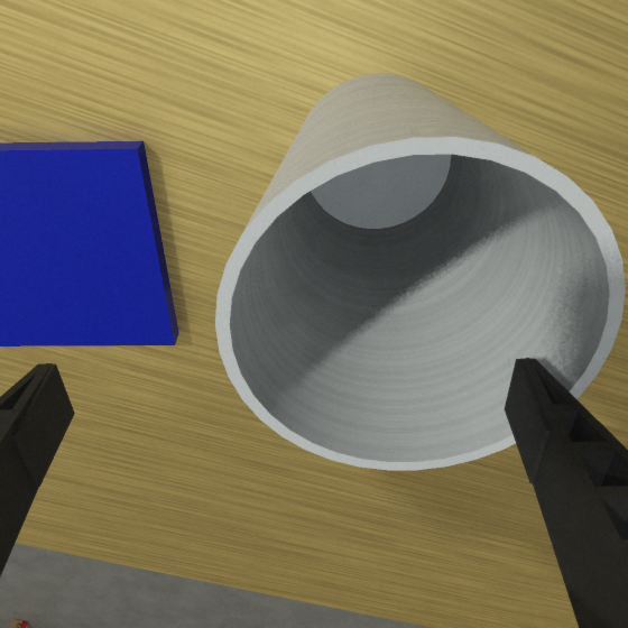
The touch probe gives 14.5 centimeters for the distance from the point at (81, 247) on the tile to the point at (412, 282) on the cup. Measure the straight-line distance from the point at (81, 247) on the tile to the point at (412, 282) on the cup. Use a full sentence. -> The straight-line distance between the point at (81, 247) on the tile and the point at (412, 282) on the cup is 14.5 centimeters.
